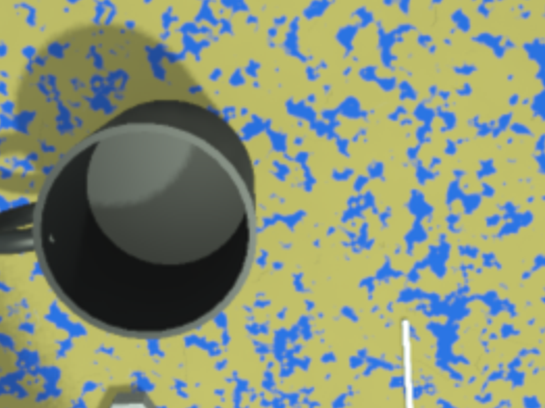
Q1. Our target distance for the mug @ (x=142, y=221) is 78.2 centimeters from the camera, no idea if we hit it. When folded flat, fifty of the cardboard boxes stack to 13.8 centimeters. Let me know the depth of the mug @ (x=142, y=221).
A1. 38.7 centimeters.

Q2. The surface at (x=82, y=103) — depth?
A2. 37.6 centimeters.

